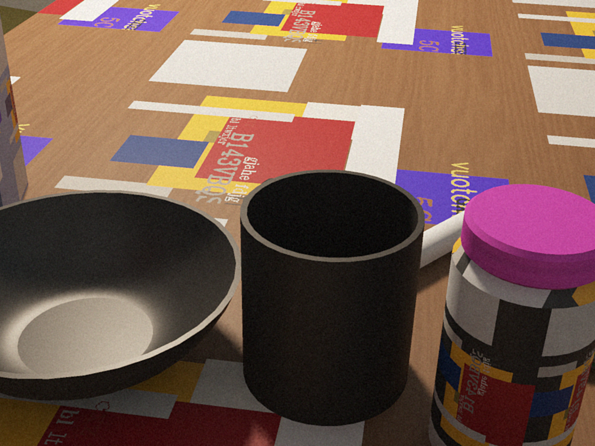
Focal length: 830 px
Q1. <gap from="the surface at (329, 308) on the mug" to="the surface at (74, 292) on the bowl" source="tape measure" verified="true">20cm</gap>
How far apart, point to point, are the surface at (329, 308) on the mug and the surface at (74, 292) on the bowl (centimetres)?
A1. 20 cm.

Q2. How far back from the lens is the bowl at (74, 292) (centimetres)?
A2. ~51.8 cm.

